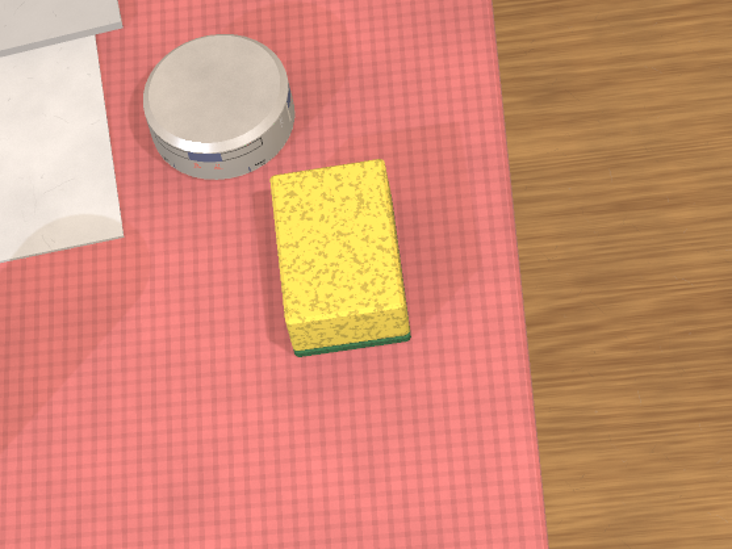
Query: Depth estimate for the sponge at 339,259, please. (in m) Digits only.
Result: 1.57
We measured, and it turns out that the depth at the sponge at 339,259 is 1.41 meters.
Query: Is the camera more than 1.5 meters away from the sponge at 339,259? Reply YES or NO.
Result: NO
